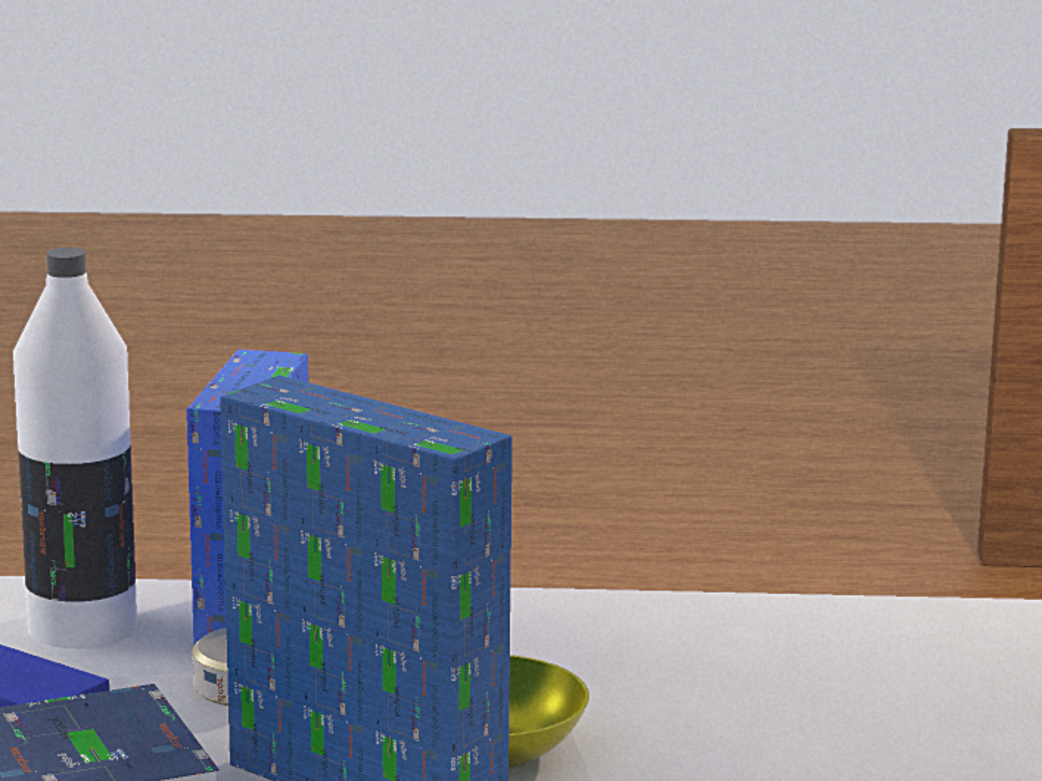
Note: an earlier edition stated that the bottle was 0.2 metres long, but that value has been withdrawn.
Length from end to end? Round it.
It's 0.3 metres long.
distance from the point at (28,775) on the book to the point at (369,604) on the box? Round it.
About 0.3 metres.
